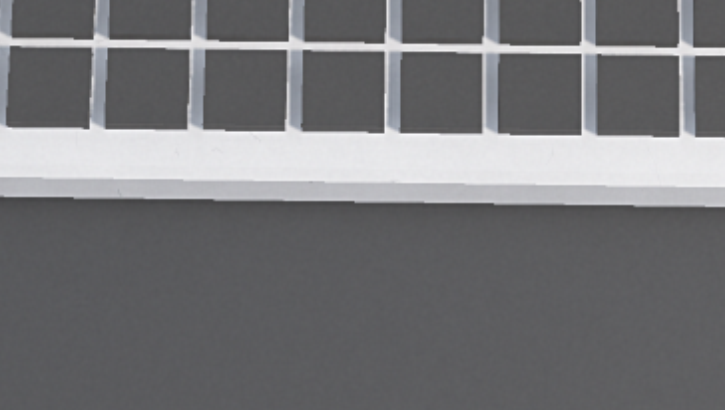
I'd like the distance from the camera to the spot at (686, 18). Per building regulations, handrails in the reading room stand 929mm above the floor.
770mm
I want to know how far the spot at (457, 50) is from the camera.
767mm
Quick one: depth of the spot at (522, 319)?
761mm
